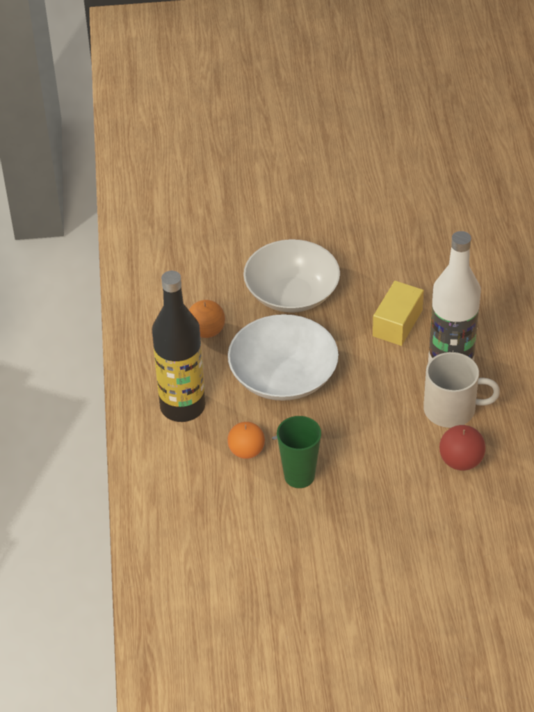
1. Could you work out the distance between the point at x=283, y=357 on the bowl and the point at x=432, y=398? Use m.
0.28m
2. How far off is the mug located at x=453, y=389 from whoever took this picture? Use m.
2.9m
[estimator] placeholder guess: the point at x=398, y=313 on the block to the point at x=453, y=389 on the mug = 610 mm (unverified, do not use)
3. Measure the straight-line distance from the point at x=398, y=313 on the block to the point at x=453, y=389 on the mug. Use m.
0.16m
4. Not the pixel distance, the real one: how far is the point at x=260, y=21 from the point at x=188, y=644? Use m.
1.5m
